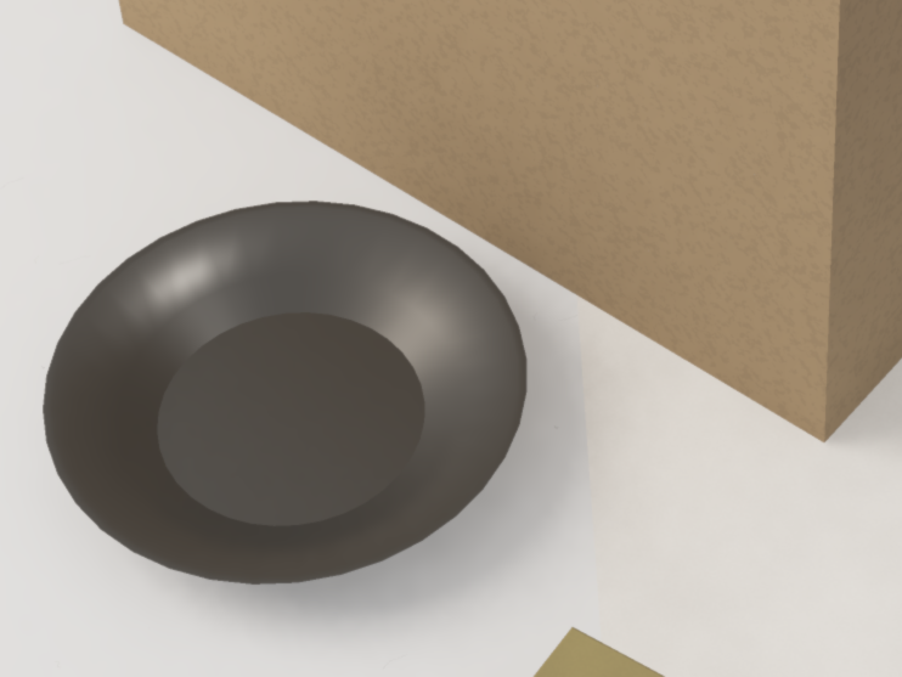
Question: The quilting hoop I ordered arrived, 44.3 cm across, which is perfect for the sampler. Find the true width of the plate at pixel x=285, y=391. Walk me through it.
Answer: Distance from the camera ≈ 101.7 cm
Edges: (45, 432), (524, 352)
Span in the image = √((524 − 45)² + (432 − 352)²) = 486 px
Focal length ≈ 3310 px
Real span = distance from the camera × span in the image / focal length = 101.7 × 486 / 3310 = 14.9 cm
